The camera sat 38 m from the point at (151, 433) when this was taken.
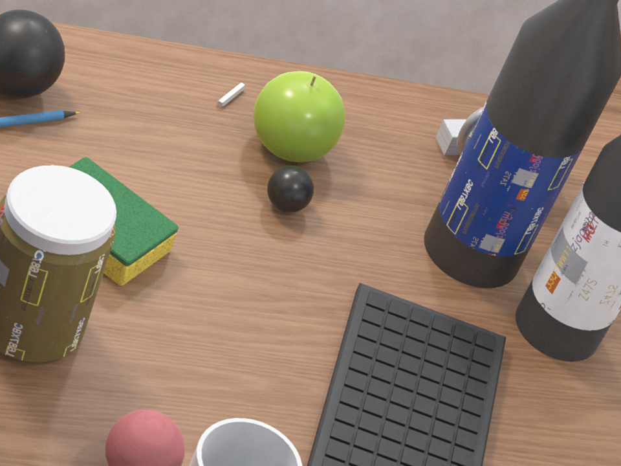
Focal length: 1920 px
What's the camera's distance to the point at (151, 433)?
38 m can't be right. It looks like about 1.35 m.
